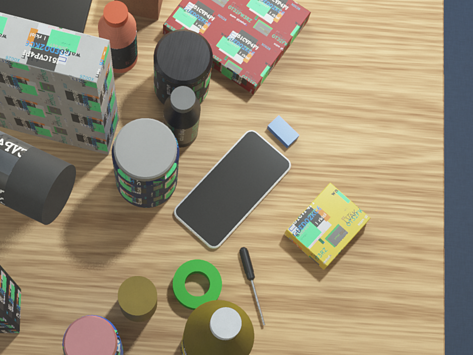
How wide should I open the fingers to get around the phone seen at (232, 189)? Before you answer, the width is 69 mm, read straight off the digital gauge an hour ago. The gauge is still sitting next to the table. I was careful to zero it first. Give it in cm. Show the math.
Real size ≈ 6.9 cm (your figure)
Answer: 6.9 cm
